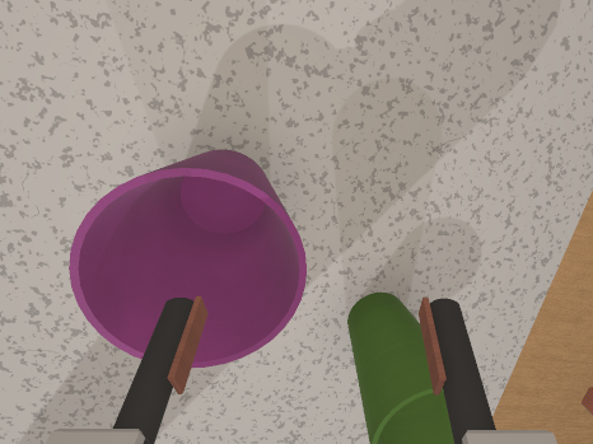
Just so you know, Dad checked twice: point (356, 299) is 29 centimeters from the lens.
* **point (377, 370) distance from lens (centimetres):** 21.7
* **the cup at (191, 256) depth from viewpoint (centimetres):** 22.4
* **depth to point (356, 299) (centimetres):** 29
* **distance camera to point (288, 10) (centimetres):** 21.3
